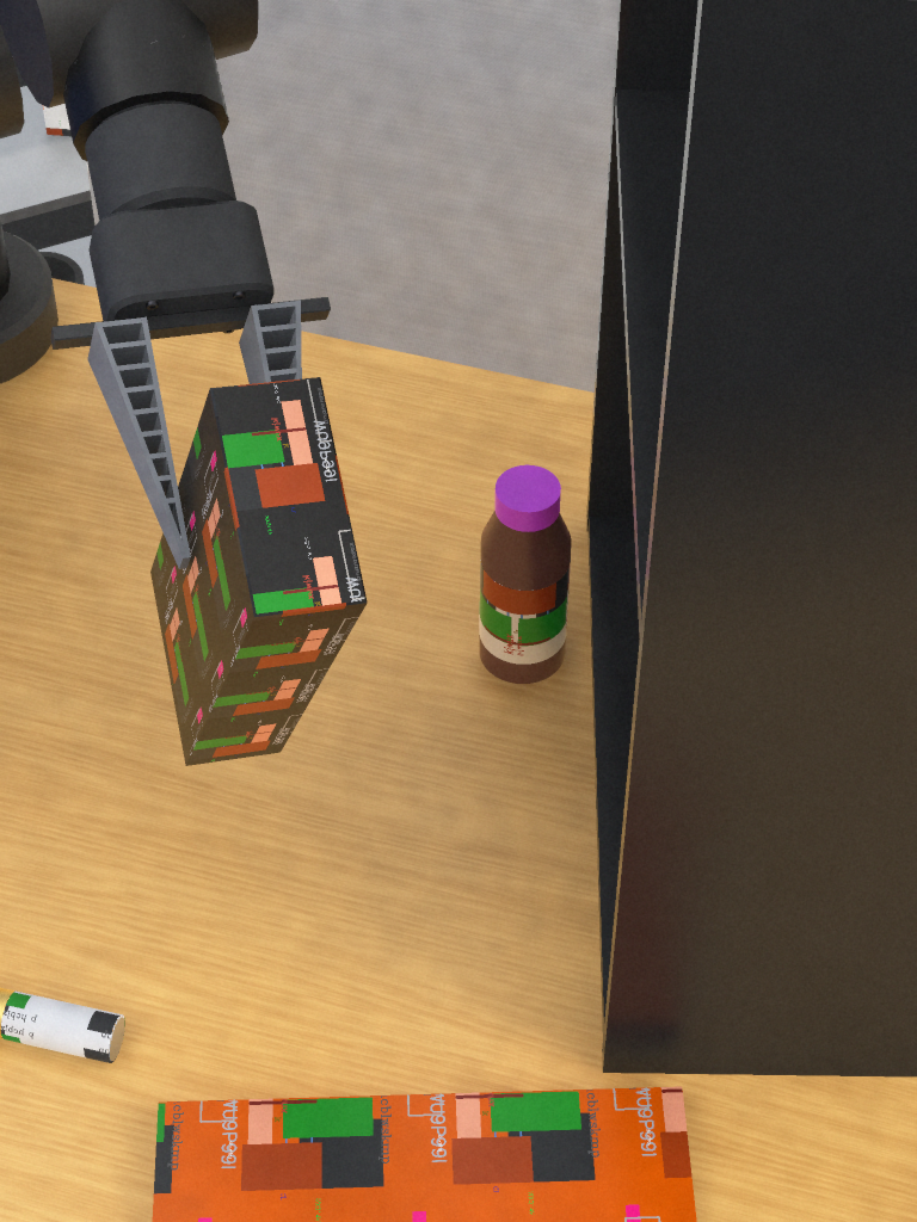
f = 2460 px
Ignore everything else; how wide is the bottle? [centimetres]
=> 4.1 centimetres
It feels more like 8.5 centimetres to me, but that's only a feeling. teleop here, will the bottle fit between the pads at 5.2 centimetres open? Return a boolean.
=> true
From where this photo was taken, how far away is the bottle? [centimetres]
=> 113.5 centimetres
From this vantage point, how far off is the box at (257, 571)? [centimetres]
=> 82.4 centimetres
